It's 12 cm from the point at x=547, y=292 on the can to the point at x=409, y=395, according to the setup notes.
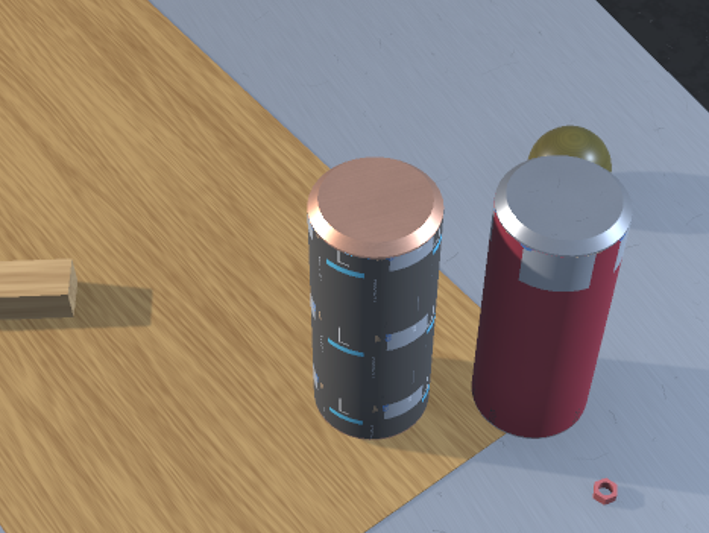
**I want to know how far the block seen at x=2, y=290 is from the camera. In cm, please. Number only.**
82.4

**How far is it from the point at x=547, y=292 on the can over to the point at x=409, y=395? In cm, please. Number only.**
12

